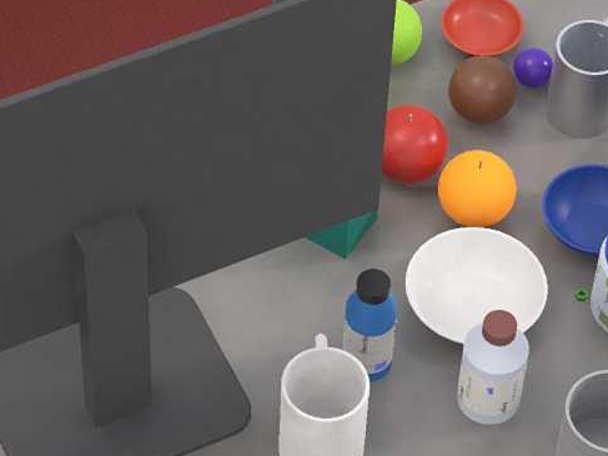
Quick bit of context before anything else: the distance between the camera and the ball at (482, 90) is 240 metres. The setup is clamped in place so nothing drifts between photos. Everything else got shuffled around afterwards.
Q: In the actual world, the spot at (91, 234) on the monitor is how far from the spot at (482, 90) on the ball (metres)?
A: They're about 0.53 metres apart.
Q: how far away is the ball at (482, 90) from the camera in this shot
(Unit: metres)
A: I think there's been a mix-up: it looks like 2.51 metres, not 240 metres.
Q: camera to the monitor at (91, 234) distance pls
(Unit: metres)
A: Its depth is about 2.13 metres.
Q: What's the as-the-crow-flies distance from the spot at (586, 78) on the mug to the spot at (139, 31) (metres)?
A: 1.07 metres
